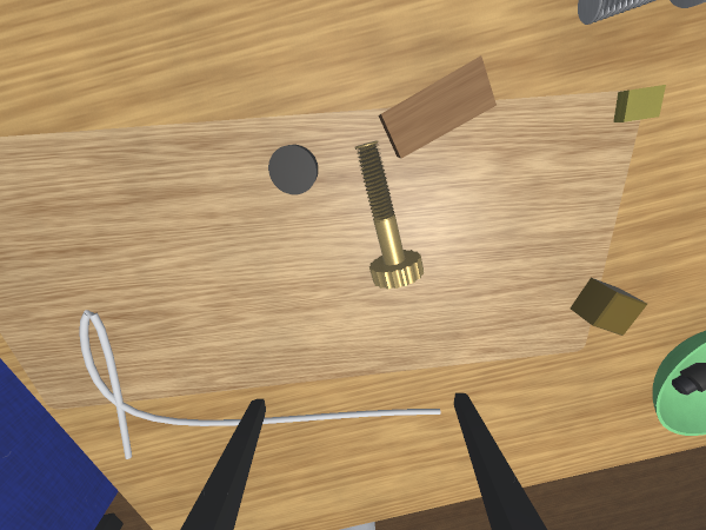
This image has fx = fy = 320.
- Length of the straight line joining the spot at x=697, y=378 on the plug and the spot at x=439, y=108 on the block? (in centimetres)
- 35 centimeters.
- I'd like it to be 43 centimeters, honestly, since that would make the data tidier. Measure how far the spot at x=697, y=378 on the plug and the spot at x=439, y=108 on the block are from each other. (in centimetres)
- 35 centimeters.
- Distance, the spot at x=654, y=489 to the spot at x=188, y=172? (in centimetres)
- 288 centimeters.
